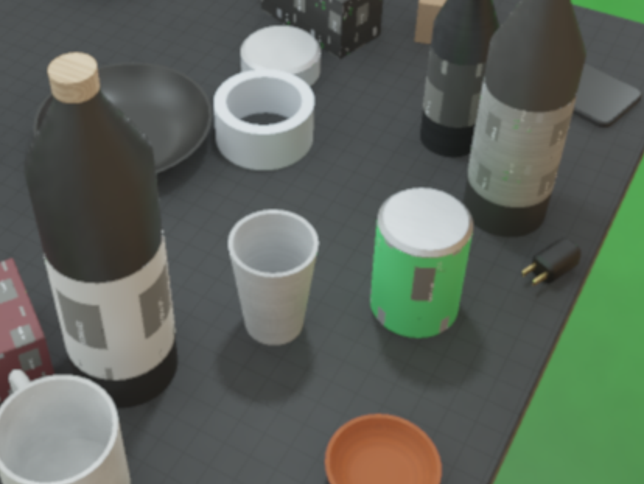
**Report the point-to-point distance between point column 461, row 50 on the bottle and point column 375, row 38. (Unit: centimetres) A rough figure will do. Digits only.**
24

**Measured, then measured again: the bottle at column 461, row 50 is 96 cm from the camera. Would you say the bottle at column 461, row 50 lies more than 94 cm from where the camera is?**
Yep.

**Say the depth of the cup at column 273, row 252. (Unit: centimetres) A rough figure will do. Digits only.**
89

